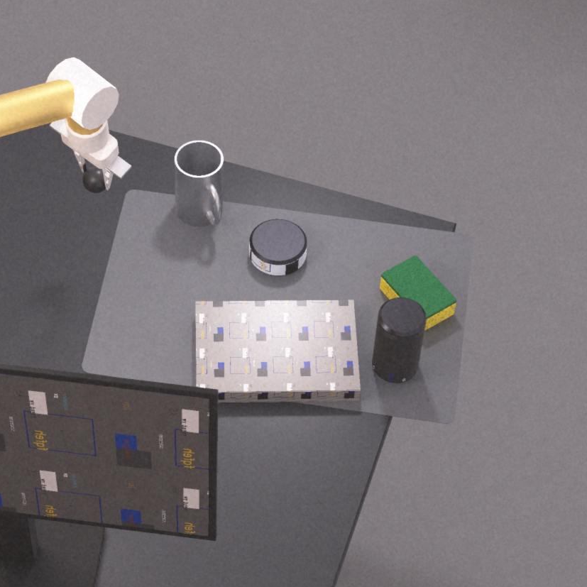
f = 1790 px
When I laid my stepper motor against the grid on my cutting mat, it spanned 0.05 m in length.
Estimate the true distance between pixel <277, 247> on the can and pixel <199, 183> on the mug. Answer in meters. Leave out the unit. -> 0.15
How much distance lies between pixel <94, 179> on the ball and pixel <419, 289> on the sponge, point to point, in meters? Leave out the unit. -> 0.49
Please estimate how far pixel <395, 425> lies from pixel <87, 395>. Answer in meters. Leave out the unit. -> 1.38
